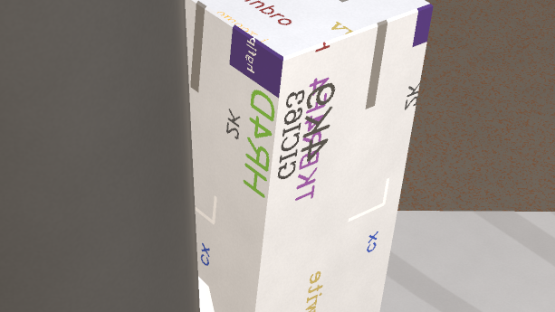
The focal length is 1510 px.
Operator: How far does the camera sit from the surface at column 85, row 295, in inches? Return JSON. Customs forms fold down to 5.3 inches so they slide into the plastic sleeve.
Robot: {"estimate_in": 10.8}
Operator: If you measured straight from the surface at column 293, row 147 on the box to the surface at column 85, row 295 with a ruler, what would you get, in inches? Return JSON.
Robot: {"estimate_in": 8.9}
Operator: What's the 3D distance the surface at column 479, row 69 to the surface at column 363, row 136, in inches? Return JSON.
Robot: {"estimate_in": 78.8}
